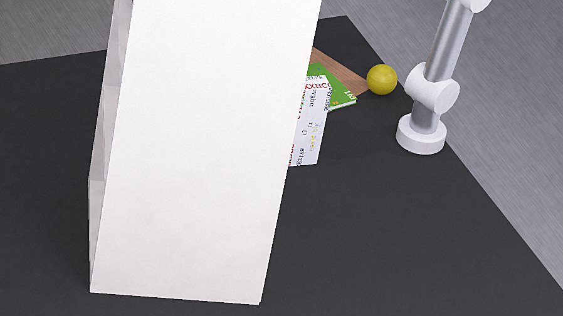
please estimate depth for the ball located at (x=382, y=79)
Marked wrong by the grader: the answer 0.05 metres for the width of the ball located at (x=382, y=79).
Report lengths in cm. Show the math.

True size: about 5.5 cm
Opposite edges: (371, 90), (392, 69)
Size in the image = sqrt((392 - 371)^2 + (90 - 69)^2) = 30 px
Focal length: about 2700 px
Depth = focal length * true size / size in the image = 2700 * 5.5 / 30 = 495.0 cm
